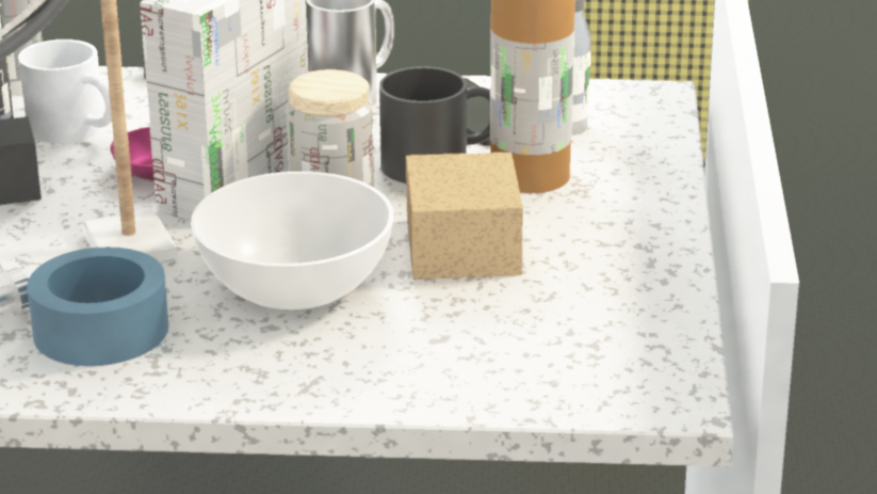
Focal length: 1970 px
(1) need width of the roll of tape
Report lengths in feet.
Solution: 0.3
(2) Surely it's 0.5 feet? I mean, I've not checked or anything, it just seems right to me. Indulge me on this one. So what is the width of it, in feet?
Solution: 0.3
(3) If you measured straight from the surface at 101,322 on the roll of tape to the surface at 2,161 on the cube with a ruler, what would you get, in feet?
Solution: 1
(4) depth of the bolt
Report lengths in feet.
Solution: 5.2
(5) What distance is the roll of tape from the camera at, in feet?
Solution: 5
